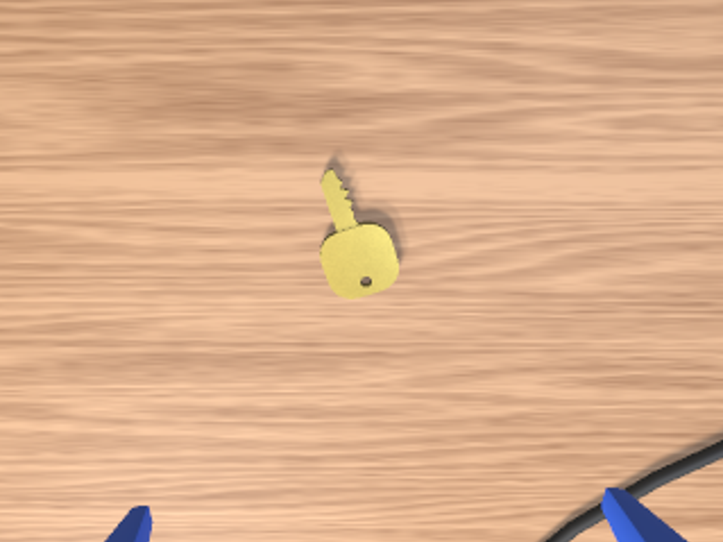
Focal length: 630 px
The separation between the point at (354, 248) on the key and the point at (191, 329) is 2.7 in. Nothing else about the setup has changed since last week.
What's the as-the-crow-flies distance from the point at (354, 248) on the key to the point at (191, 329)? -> 2.7 in
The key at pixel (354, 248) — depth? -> 8.6 in
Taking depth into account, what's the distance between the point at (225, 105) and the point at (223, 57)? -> 0.5 in
